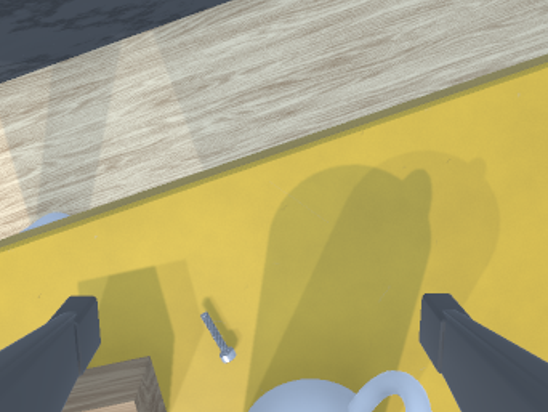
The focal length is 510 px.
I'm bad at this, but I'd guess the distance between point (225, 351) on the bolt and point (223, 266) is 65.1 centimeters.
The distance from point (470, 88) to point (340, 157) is 6.5 centimeters.
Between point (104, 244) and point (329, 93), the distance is 70.8 centimeters.
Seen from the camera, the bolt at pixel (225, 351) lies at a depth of 24.8 centimeters.
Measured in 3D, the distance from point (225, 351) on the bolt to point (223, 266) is 4.2 centimeters.
